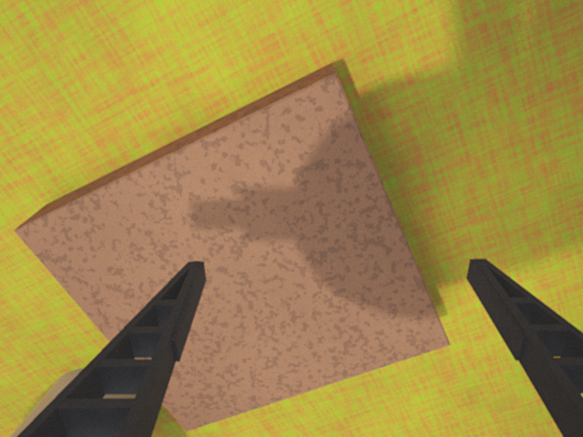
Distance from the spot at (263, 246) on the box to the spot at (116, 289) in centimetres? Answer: 6.8 centimeters.
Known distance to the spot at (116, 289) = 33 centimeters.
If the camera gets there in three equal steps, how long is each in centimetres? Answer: 11 centimeters.
